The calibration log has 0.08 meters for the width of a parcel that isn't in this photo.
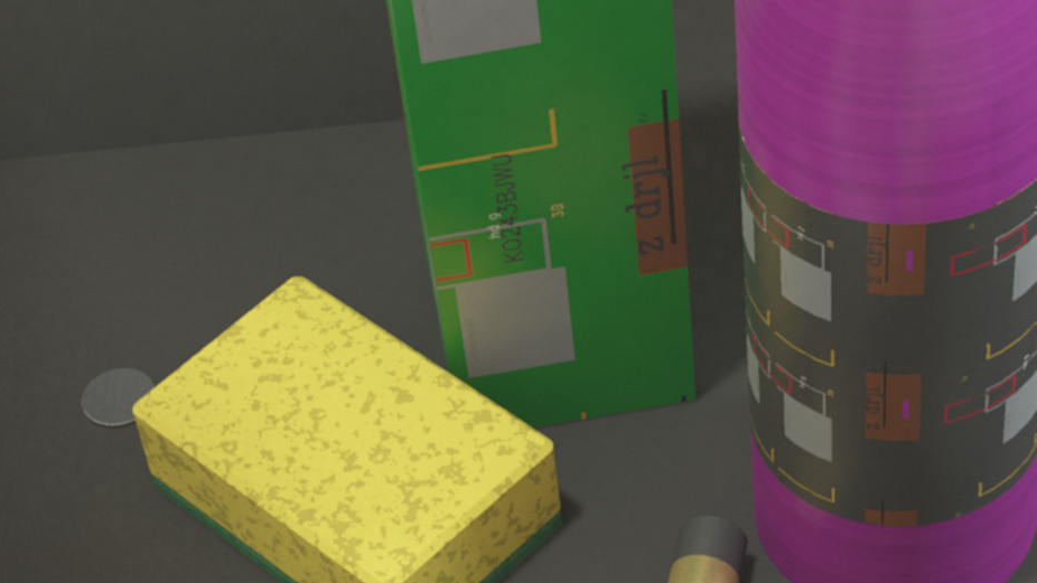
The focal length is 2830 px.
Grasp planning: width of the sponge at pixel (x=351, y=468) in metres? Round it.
0.07 meters
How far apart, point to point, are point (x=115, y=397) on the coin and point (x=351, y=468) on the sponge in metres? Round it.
0.1 meters
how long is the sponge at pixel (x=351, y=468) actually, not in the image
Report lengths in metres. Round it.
0.11 meters
